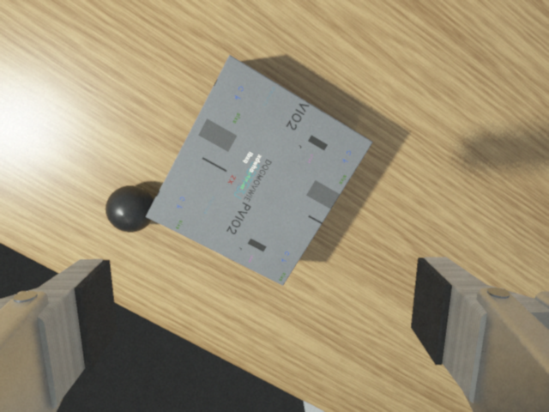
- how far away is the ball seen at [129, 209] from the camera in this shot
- The range from the camera to the ball seen at [129, 209] is 332 millimetres.
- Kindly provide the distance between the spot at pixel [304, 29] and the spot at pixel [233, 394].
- Taking depth into account, the spot at pixel [304, 29] and the spot at pixel [233, 394] are 798 millimetres apart.
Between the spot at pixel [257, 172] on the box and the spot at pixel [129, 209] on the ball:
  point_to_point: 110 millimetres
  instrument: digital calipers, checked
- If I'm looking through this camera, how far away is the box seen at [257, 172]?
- Measured from the camera, the box seen at [257, 172] is 297 millimetres away.
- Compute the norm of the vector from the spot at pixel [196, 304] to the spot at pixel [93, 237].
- Between the spot at pixel [196, 304] and the spot at pixel [93, 237], the distance is 115 millimetres.
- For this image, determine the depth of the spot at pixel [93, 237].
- Measured from the camera, the spot at pixel [93, 237] is 361 millimetres away.
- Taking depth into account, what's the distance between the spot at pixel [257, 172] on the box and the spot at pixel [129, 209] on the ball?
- The vector from the spot at pixel [257, 172] on the box to the spot at pixel [129, 209] on the ball has a length of 110 millimetres.
